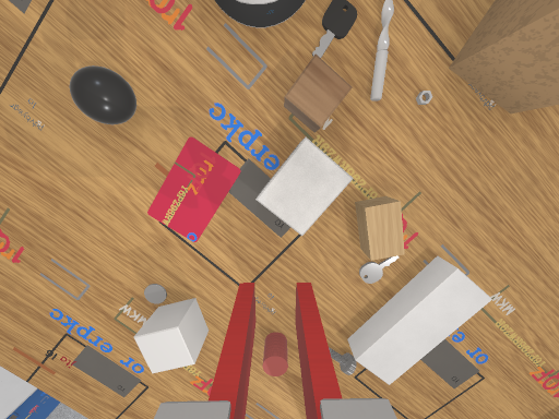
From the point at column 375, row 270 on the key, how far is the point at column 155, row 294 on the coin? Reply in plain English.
I get 226 mm.
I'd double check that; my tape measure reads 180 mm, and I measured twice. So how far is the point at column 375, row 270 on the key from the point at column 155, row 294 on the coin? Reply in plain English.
Based on your figure, 180 mm.
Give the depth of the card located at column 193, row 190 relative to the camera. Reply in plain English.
The camera is 161 mm from the card located at column 193, row 190.
